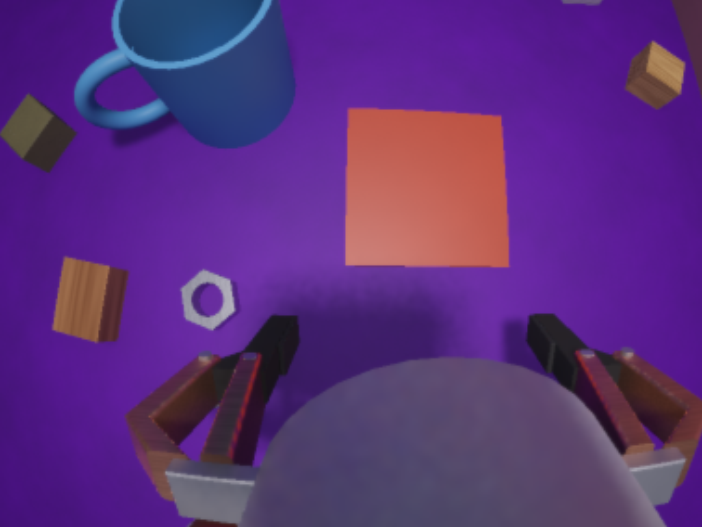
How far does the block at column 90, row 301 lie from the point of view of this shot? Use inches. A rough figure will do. 8 in or so.
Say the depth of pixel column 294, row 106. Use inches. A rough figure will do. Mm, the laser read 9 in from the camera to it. No need to estimate: it's 9 in.
